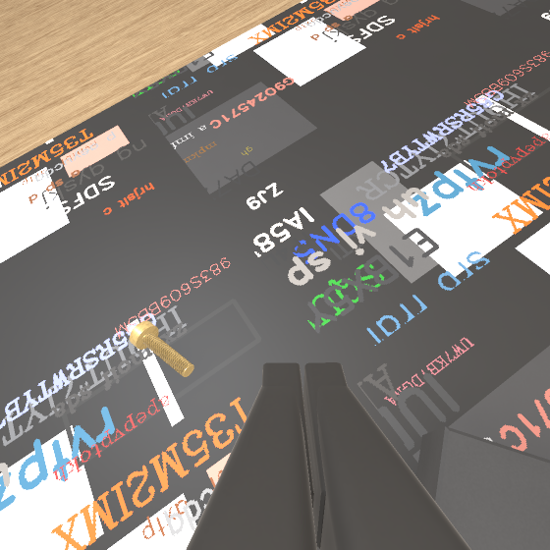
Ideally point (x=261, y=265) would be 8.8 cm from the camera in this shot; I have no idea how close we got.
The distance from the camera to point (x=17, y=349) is 22 cm.
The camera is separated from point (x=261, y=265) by 21.7 cm.
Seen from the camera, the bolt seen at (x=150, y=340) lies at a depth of 19.4 cm.
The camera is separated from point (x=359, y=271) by 20.4 cm.
